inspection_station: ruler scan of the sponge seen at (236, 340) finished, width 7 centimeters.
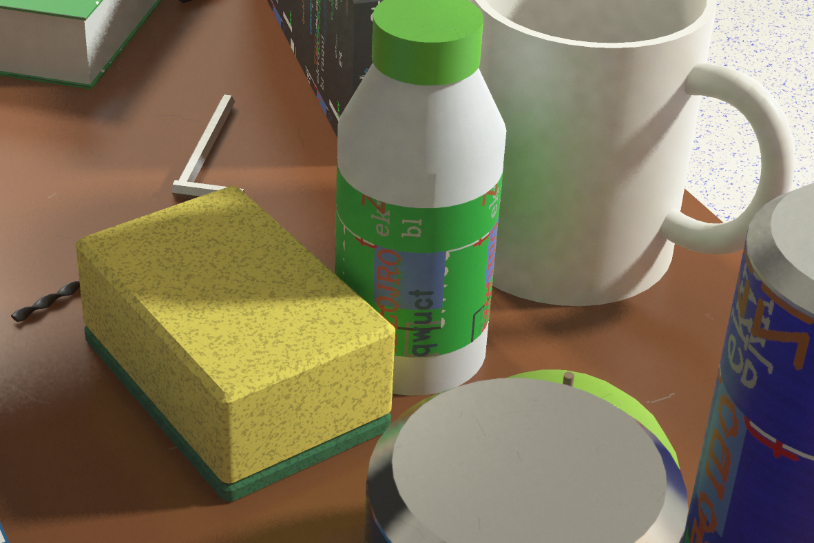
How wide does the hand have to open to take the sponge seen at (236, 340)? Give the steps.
Real size ~ 7.0 cm (from the question)
So the width is 7.0 cm.
